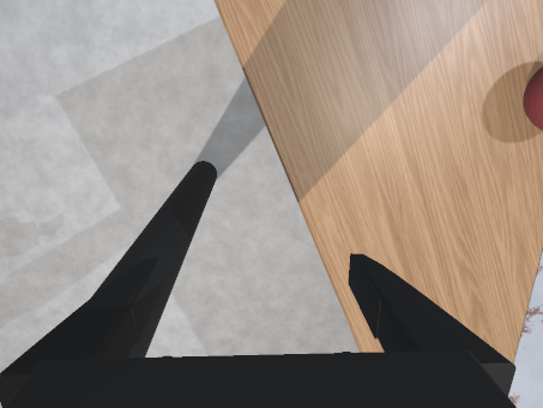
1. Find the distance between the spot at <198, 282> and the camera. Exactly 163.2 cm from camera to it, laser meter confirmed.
163.2 cm from the camera.
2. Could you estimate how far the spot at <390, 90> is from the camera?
33.8 cm.
